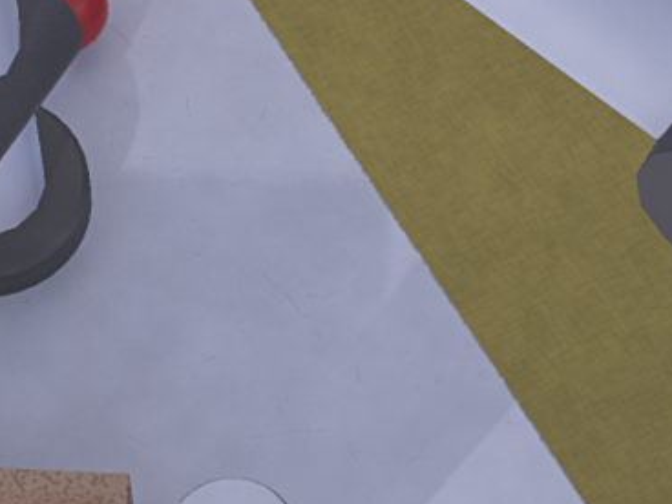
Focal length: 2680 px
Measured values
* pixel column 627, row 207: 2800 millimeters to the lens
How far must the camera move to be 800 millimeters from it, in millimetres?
2000
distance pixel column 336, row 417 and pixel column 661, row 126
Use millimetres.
579
